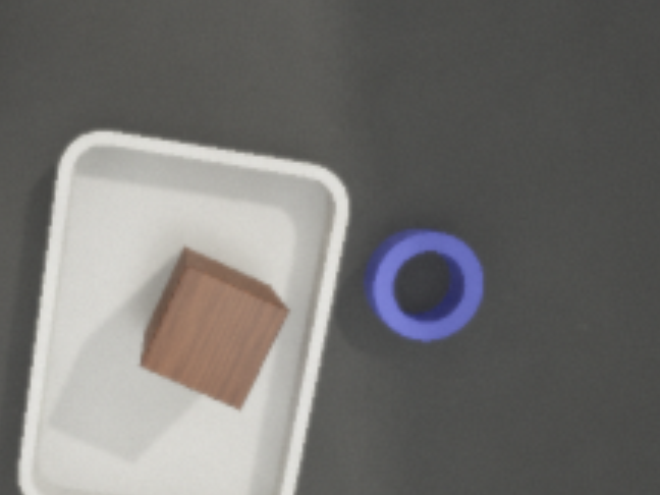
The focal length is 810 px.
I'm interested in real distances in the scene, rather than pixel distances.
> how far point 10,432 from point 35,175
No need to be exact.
12 centimetres
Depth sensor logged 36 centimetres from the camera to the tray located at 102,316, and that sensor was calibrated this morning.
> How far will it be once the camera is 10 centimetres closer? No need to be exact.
26 centimetres
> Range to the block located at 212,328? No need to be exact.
31 centimetres
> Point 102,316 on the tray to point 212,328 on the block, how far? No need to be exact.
8 centimetres
